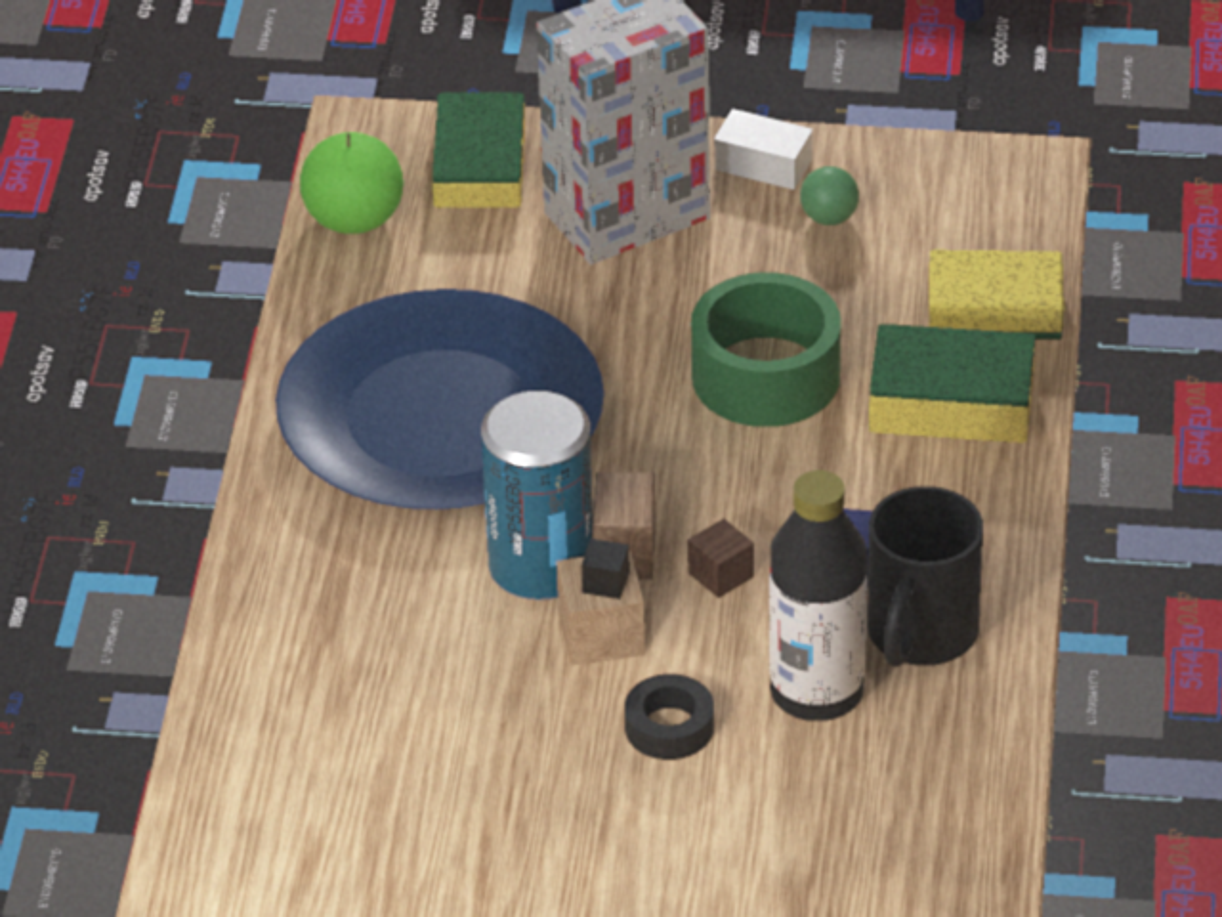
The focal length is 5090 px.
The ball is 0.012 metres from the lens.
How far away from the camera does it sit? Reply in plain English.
It looks closer to 3.38 metres, so I'd double-check that 0.012 metres.

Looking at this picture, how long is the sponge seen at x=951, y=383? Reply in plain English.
I'd put the sponge seen at x=951, y=383 at 0.1 metres.

